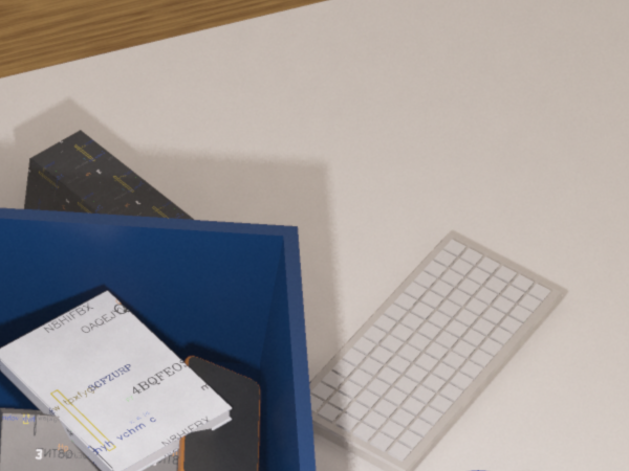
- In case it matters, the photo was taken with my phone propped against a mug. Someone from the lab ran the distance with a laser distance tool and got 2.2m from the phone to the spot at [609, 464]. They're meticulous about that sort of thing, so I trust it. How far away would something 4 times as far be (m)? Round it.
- 8.8m
